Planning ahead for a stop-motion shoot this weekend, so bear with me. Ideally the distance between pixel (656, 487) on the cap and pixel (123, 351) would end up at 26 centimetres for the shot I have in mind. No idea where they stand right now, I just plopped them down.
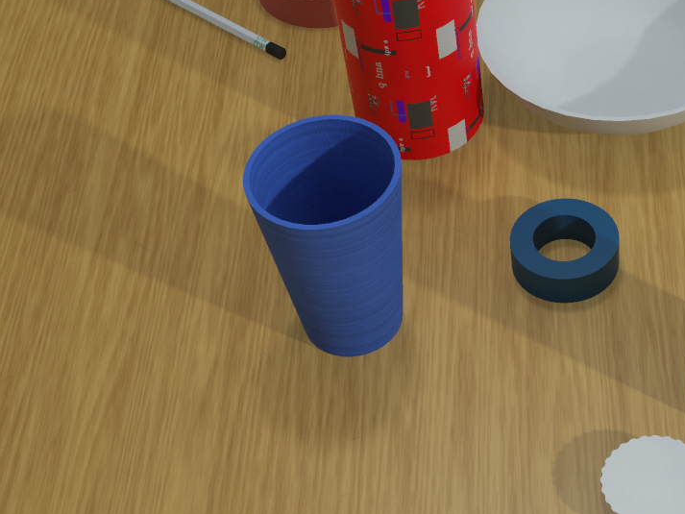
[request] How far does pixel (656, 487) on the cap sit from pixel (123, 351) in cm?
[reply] The direct distance between pixel (656, 487) on the cap and pixel (123, 351) works out to 28.5 centimetres.
